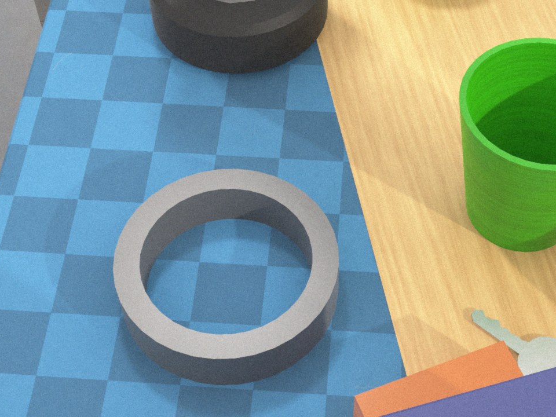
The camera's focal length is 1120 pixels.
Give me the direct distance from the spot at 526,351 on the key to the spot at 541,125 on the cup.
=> 4.3 inches.
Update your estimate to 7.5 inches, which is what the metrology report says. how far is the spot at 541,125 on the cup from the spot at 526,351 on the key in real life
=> 7.5 inches.
